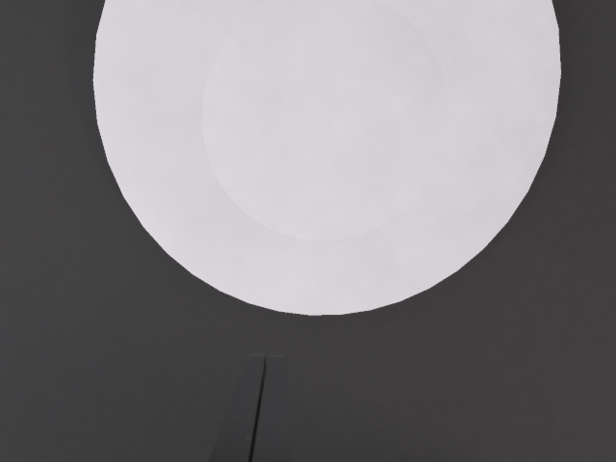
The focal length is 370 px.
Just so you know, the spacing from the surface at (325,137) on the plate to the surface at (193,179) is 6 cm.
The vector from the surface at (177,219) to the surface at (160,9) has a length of 8.1 cm.
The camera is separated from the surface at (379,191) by 16.5 cm.
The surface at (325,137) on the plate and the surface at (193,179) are 6 cm apart.
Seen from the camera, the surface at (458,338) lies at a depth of 21 cm.
